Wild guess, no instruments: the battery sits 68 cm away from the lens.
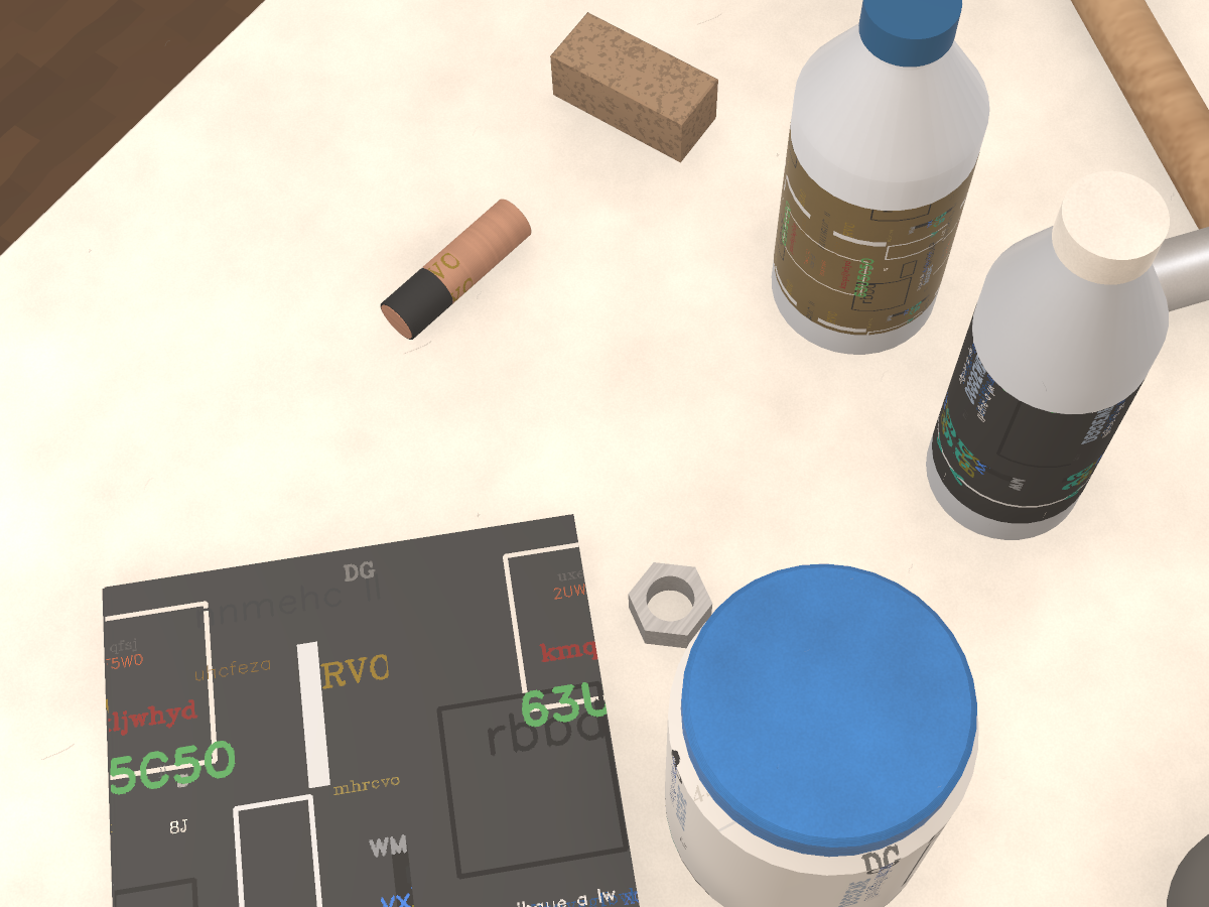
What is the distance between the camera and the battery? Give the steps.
Actual span ≈ 6.8 cm
Edge pixels: (392, 325), (520, 211)
Span in pixels = √((520 - 392)² + (325 - 211)²) = 171 px
Focal length ≈ 1700 px
Depth = focal length · actual span / span in pixels = 1700 · 6.8 / 171 = 67.6 cm
